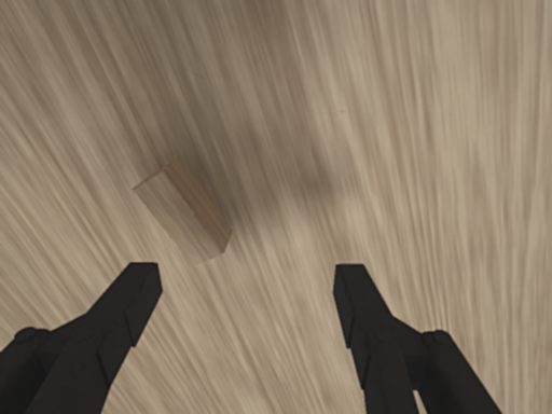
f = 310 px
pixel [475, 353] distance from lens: 0.23 meters
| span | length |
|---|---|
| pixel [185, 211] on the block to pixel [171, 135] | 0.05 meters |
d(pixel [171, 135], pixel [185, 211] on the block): 0.05 meters
